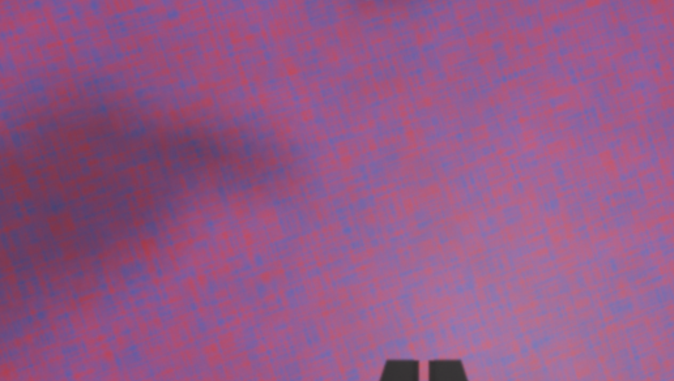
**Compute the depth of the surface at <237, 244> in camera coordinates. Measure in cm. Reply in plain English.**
It's about 30.6 centimeters away.

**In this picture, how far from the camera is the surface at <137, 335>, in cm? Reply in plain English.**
About 30.5 centimeters.

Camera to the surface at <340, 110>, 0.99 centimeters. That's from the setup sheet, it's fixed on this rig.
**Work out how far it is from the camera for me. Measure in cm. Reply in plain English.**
It looks closer to 30.7 centimeters, so I'd double-check that 0.99 centimeters.

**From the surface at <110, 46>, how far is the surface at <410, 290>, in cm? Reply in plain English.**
Approximately 15.6 centimeters.

